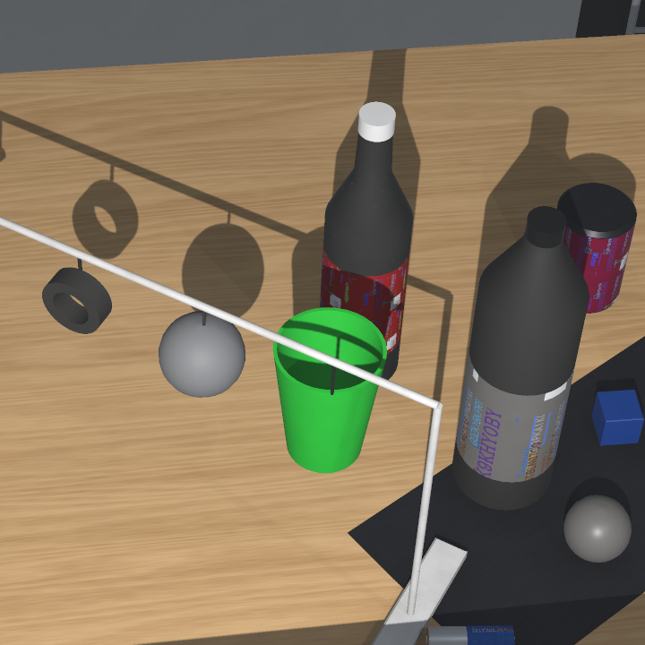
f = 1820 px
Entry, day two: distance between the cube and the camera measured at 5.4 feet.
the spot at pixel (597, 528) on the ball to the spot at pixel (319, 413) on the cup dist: 1 foot
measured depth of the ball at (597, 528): 5.1 feet
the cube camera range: 5.4 feet
